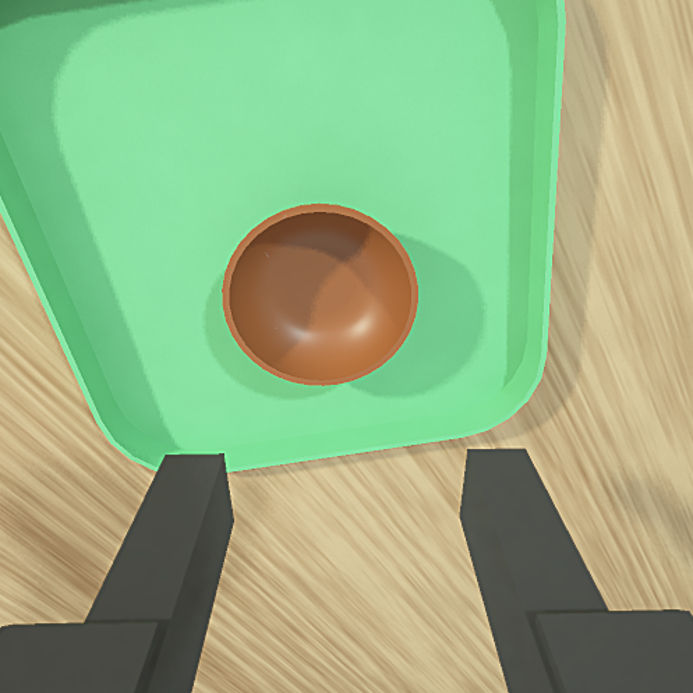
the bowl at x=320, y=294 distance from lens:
240 millimetres
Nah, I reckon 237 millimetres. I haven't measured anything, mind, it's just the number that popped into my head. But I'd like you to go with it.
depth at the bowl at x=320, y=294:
240 millimetres
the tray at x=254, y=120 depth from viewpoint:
207 millimetres
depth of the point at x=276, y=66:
198 millimetres
